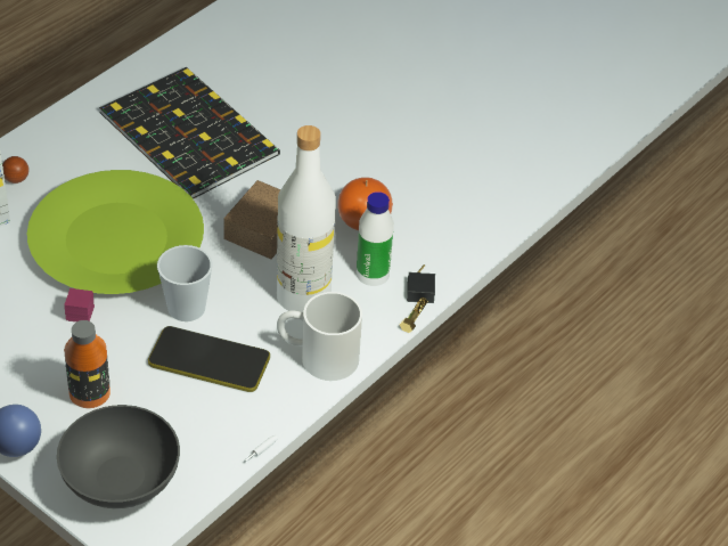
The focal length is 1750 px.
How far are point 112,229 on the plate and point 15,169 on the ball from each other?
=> 0.17 m
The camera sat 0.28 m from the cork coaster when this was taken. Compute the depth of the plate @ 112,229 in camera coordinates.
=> 2.5 m
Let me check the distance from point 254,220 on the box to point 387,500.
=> 0.68 m
